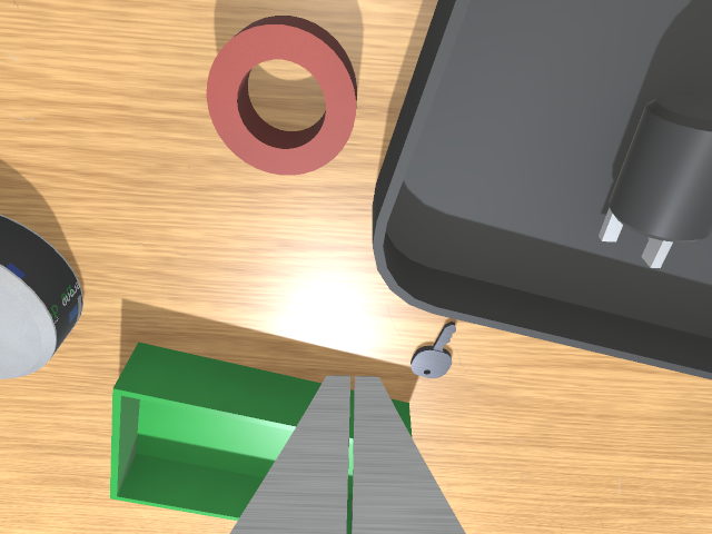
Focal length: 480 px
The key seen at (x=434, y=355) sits 10.5 inches from the camera.
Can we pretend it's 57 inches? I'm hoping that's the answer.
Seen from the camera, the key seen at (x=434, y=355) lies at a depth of 10.5 inches.
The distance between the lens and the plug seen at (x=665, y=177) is 6.7 inches.
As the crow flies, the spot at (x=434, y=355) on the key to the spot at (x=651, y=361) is 4.1 inches.
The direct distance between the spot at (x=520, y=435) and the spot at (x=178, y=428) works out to 8.7 inches.
